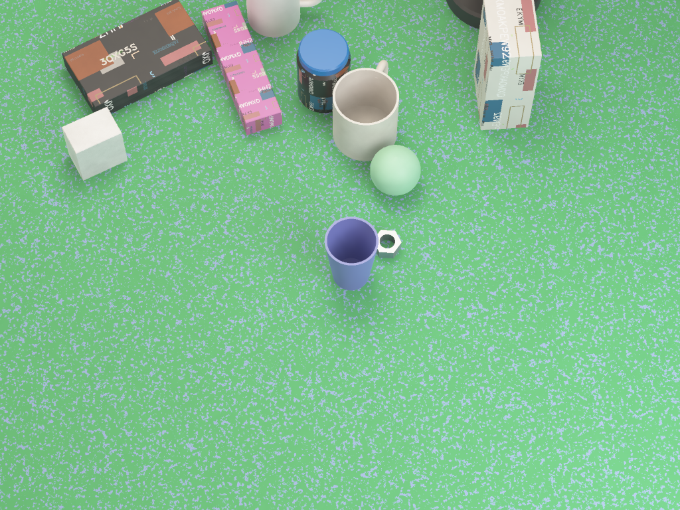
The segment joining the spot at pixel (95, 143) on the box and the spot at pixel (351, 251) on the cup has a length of 1.2 ft.
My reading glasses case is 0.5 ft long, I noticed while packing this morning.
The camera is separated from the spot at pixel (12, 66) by 8.1 ft.
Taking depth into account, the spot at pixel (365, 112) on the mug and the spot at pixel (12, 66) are 1.6 ft apart.
